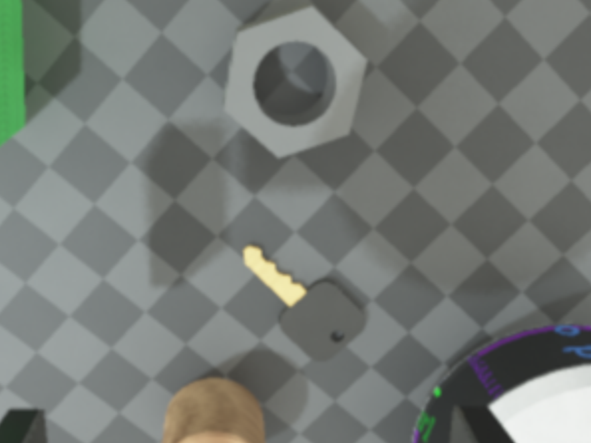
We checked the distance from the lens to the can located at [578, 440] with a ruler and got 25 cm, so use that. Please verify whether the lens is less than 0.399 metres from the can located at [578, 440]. Yes.
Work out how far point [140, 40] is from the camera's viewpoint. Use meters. 0.242
